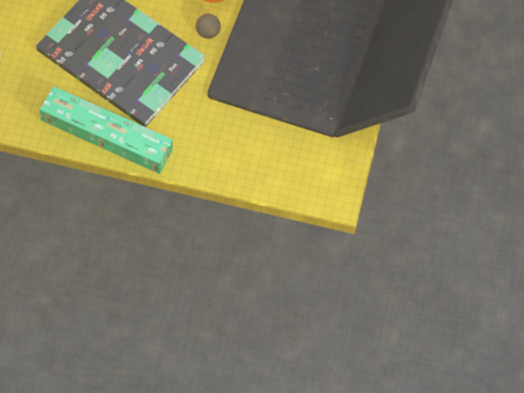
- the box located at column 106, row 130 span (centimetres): 21
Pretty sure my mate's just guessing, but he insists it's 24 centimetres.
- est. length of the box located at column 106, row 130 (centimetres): 21
